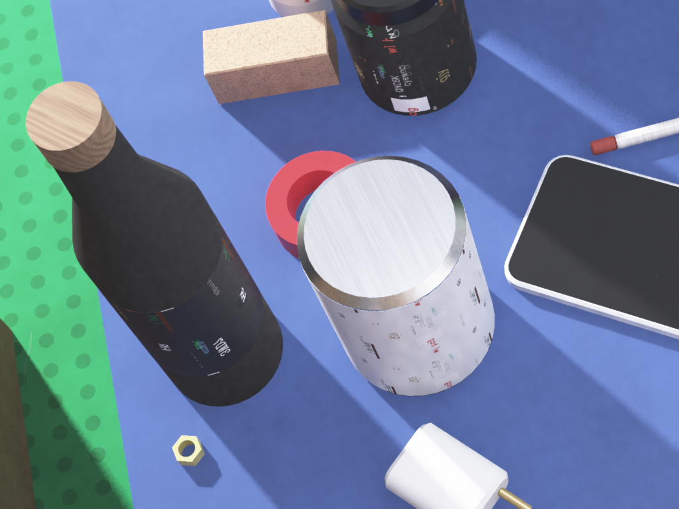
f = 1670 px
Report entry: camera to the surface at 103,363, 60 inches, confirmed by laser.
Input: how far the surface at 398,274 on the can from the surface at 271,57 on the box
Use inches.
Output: 8 inches
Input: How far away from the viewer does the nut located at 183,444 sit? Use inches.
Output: 31.7 inches
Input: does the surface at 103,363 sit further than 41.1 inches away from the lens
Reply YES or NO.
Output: YES
